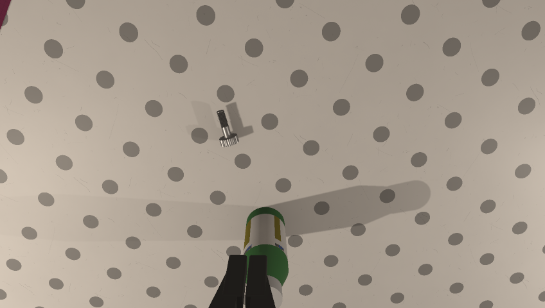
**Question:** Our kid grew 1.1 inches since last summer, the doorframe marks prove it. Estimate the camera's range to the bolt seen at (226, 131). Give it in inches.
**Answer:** 14.2 inches

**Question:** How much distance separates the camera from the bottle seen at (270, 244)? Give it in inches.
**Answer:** 13.5 inches

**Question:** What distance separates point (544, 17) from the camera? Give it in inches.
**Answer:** 13.3 inches

